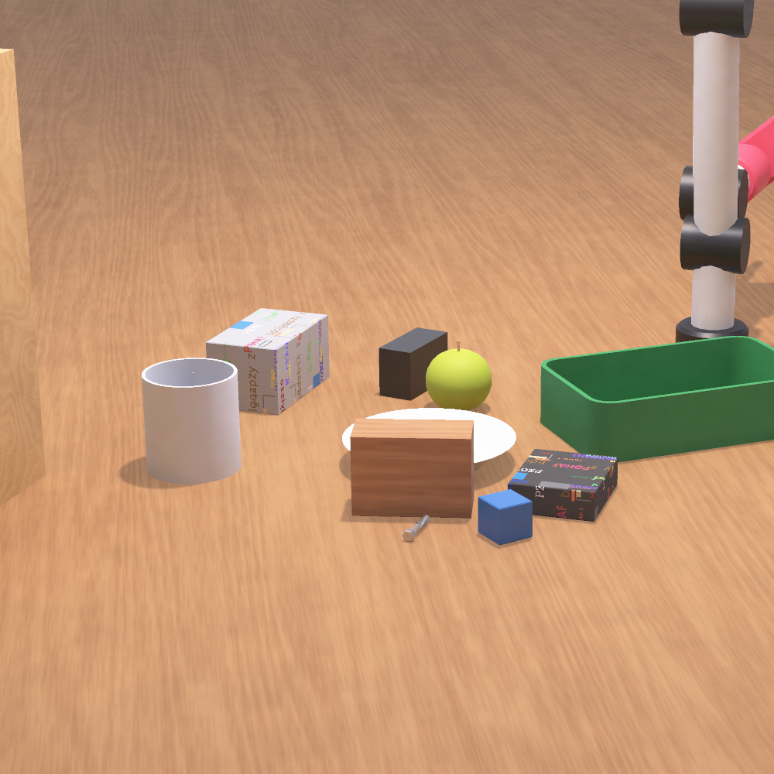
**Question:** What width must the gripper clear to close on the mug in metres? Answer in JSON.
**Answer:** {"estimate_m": 0.08}

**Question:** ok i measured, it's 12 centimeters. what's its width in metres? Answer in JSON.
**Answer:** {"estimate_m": 0.12}

